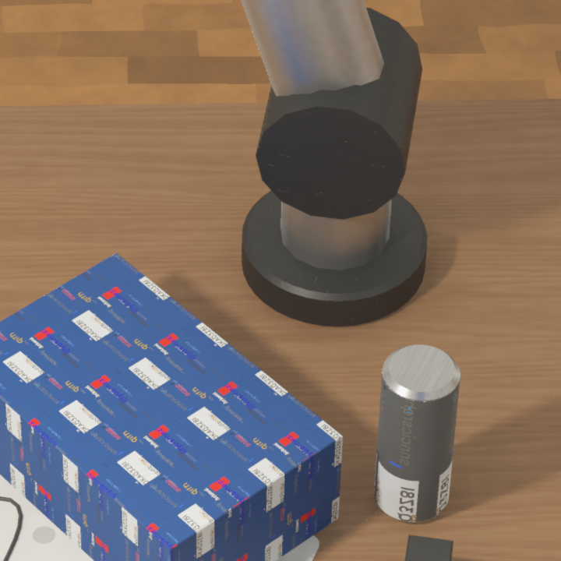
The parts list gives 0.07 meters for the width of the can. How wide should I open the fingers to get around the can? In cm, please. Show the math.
Real span ≈ 7.0 cm (from the question)
No estimate is needed, so the answer is 7.0 cm.
